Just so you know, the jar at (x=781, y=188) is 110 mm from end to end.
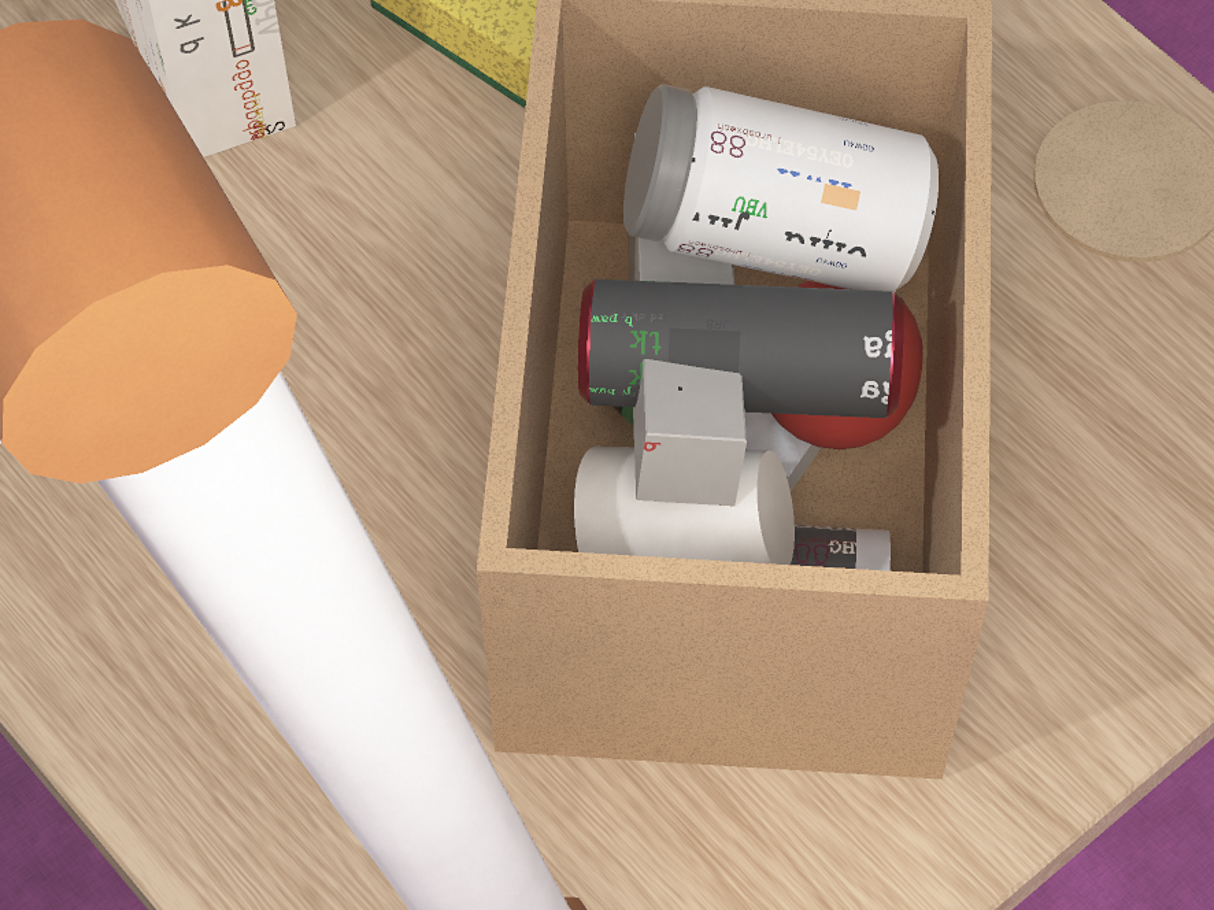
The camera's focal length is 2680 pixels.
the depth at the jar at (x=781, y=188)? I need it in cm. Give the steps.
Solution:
Physical span = 11.0 cm (given)
Endpoints: (630, 156), (932, 223)
Span in the image = √((932 − 630)² + (223 − 156)²) = 309 px
Distance from the camera = focal length × physical span ÷ span in the image = 2680 × 11.0 ÷ 309 = 95.4 cm
